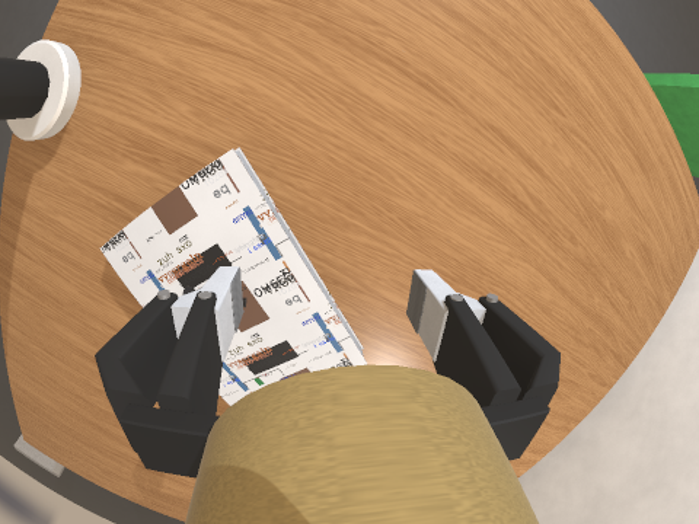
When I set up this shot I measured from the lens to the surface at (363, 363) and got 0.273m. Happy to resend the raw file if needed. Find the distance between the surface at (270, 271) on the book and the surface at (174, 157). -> 0.114m
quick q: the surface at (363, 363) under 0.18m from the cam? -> no
